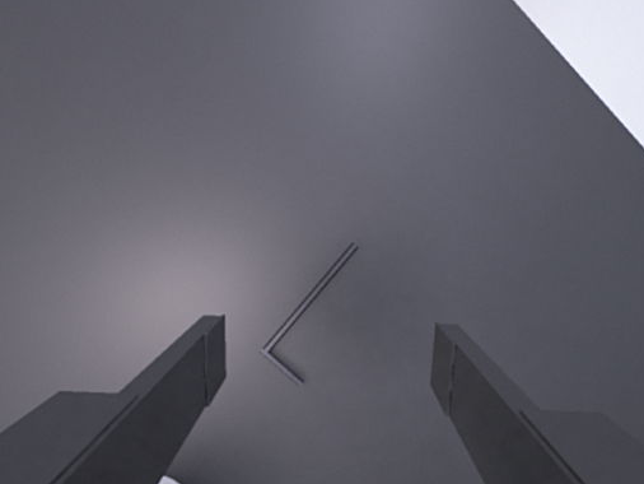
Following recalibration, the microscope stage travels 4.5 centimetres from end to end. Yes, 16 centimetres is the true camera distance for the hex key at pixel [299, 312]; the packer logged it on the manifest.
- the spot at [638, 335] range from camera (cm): 15.3
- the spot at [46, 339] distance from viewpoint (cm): 17.1
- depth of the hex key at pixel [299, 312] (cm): 16
